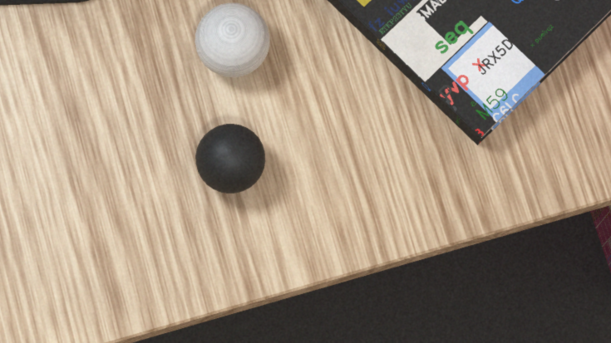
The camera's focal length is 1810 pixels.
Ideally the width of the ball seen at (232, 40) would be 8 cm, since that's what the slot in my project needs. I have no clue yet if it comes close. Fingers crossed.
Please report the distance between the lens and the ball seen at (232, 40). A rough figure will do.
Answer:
146 cm
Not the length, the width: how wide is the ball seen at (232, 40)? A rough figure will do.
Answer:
6 cm
